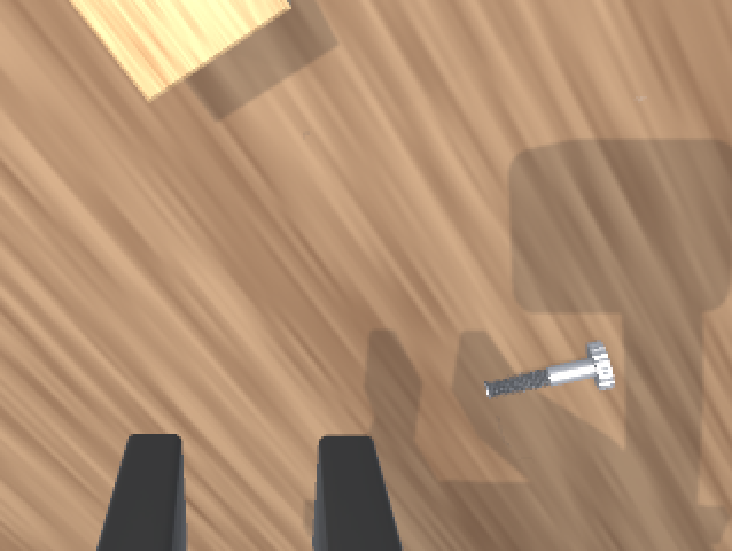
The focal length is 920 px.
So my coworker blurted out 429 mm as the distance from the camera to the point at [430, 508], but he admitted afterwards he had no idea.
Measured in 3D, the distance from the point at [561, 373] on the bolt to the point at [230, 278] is 102 mm.
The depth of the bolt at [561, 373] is 284 mm.
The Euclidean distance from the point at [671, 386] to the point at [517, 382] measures 52 mm.
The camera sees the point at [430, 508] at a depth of 326 mm.
